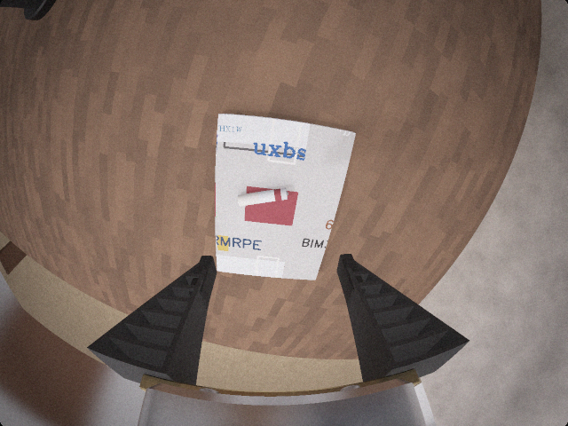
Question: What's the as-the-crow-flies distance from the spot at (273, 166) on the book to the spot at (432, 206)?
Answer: 0.194m.

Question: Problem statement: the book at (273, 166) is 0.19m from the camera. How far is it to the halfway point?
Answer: 0.095m.

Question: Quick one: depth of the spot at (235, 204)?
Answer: 0.206m.

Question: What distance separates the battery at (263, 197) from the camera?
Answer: 0.193m.

